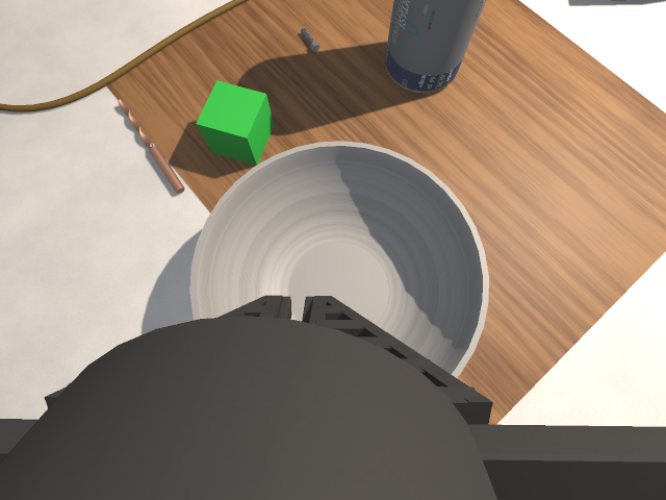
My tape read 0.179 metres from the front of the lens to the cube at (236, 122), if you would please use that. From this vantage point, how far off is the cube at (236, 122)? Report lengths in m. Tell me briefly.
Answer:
0.179 metres from the camera.
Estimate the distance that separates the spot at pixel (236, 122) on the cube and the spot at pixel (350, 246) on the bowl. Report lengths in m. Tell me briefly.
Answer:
Straight line: 0.075 metres.
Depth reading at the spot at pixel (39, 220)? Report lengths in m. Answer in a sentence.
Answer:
It's 0.192 metres away.
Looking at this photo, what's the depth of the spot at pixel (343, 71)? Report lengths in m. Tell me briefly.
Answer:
0.216 metres.
